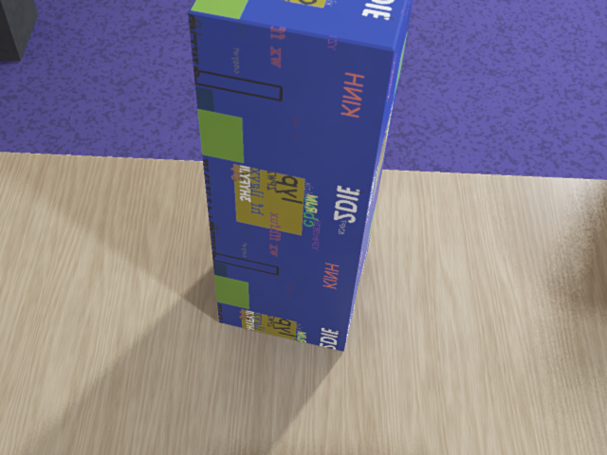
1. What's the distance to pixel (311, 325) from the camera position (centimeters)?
38.5
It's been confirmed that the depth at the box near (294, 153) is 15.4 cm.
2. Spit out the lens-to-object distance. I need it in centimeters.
15.4
